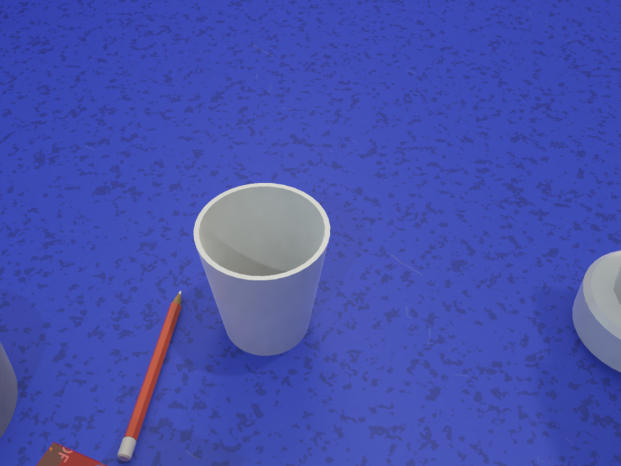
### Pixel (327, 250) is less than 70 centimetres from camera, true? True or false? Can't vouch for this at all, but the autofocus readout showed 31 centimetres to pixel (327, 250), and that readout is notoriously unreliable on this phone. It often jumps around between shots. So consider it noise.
true

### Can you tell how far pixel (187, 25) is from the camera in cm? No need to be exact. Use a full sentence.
The camera sees pixel (187, 25) at a depth of 77 centimetres.

